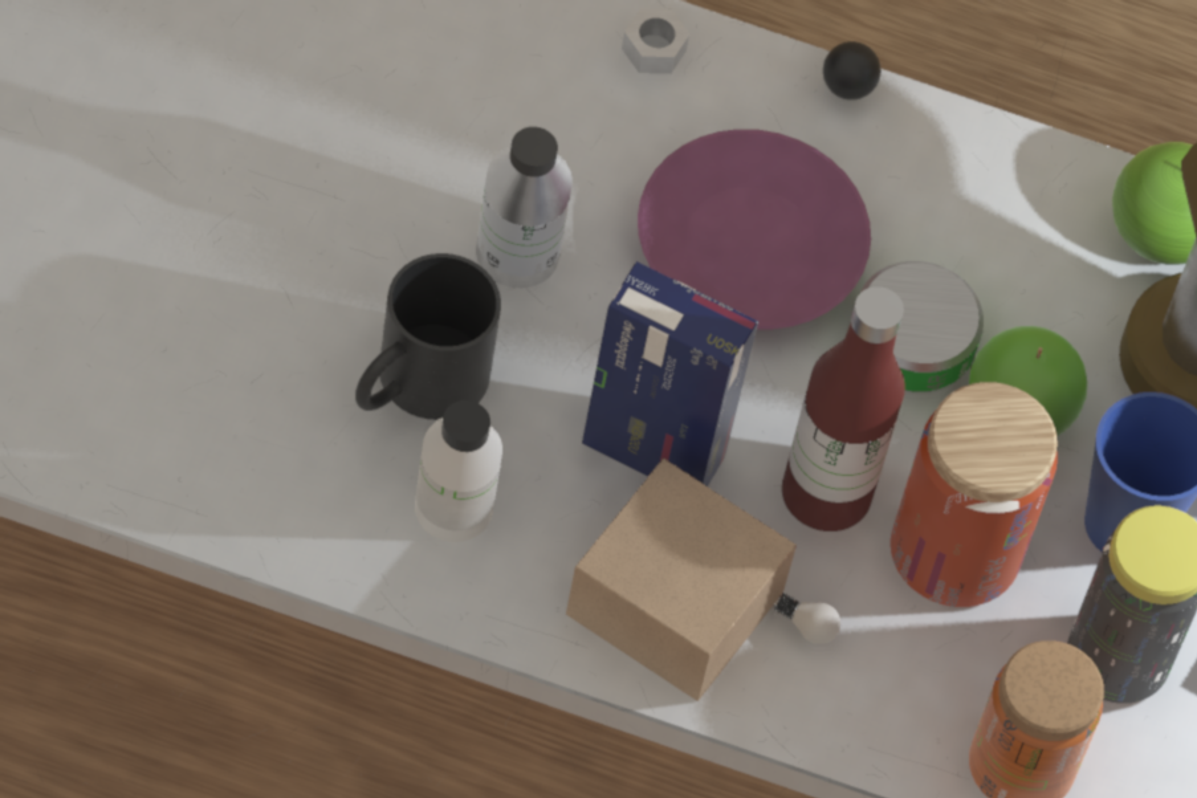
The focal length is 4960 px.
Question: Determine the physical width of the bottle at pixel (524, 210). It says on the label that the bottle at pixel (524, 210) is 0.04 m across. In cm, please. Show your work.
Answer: Actual span = 4.0 cm (as stated)
There's nothing to calculate: the width is 4.0 cm.
